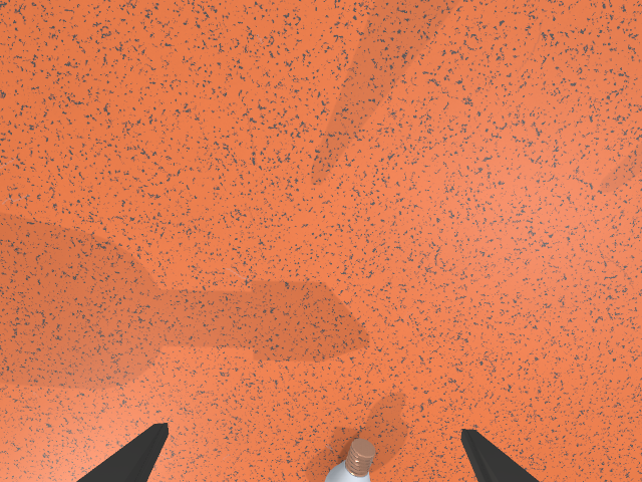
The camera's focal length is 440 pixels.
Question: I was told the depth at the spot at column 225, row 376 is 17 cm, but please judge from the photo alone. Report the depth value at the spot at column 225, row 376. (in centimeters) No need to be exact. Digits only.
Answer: 21

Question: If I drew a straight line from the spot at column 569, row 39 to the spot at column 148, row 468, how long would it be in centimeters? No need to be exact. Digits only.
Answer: 21

